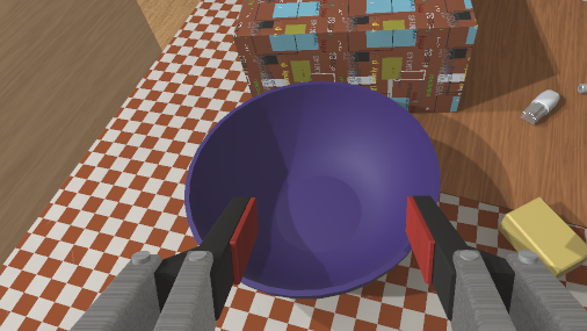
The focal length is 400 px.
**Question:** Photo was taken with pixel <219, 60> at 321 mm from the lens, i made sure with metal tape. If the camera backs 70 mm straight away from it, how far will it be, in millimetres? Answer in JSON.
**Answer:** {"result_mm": 391}

